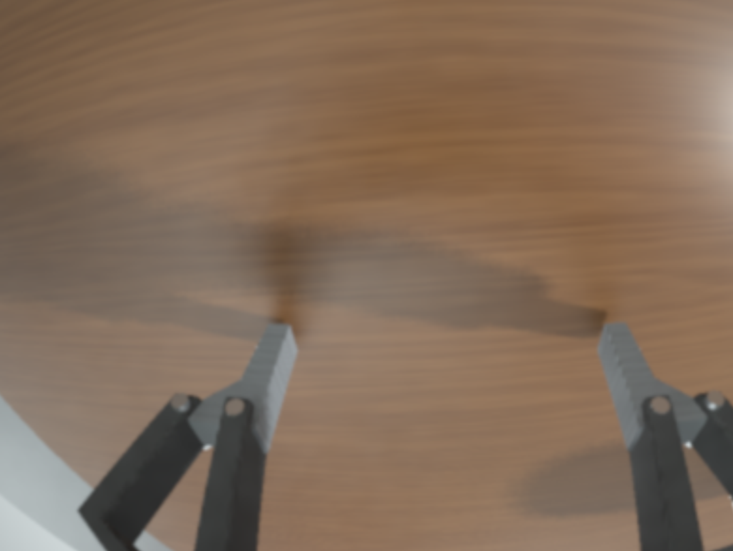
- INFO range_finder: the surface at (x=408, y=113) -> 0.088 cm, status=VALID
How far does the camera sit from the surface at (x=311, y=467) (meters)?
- 0.184 metres
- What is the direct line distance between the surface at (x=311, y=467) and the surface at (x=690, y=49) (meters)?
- 0.19 metres
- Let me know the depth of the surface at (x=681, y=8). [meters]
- 0.065 metres
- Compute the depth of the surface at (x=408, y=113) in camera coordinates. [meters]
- About 0.088 metres, going by the photo. Is 0.088 cm a typo?
